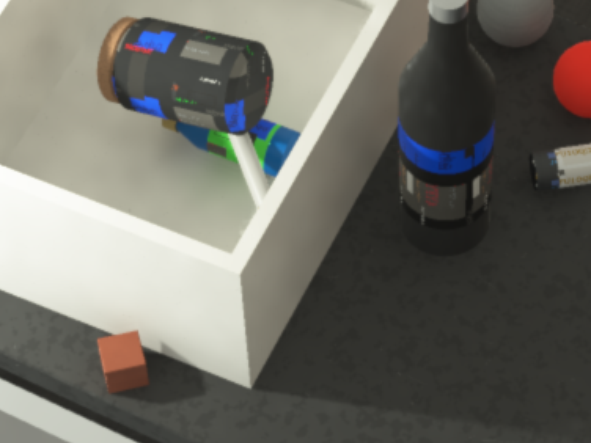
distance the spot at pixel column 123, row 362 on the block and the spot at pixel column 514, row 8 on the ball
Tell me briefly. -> It's about 1.5 ft.
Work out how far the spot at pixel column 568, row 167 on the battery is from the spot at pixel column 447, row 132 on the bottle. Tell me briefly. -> 0.6 ft
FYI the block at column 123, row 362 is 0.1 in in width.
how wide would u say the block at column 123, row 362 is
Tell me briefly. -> It looks closer to 0.1 ft, so I'd double-check that 0.1 in.
